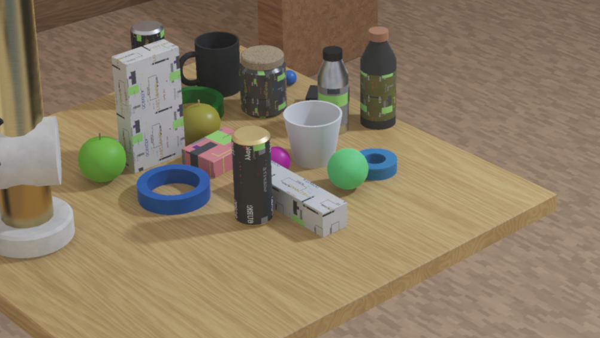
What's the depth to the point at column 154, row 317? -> 6 ft
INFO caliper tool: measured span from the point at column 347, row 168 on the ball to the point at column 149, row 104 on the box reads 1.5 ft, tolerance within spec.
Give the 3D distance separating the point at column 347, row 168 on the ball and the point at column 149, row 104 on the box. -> 1.5 ft
